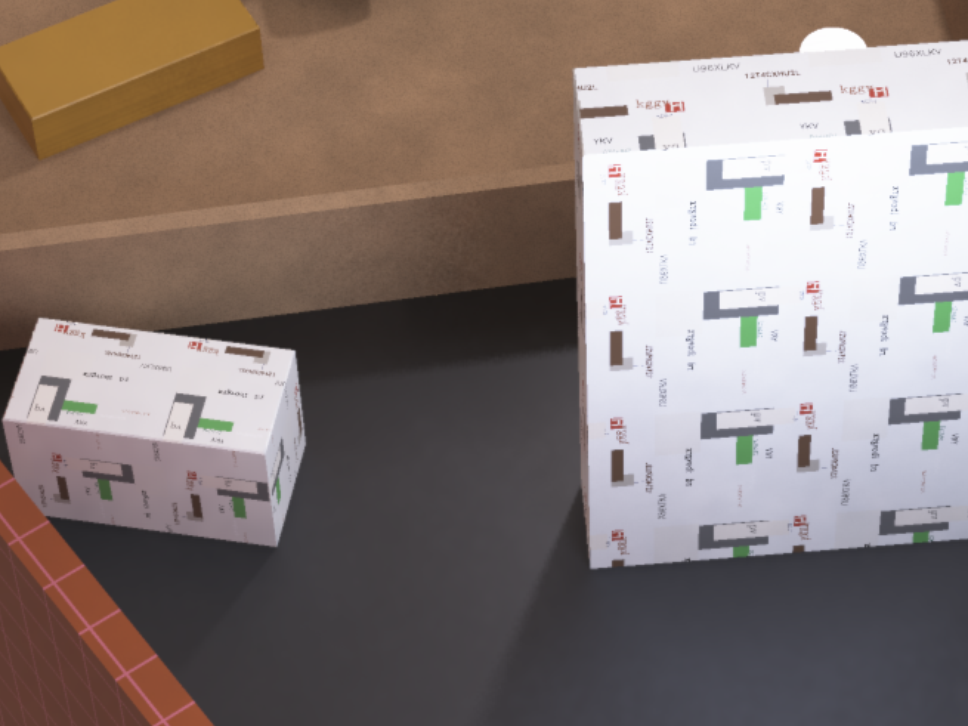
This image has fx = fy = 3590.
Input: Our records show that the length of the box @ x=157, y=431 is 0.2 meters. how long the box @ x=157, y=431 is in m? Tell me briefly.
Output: It's 0.2 meters.
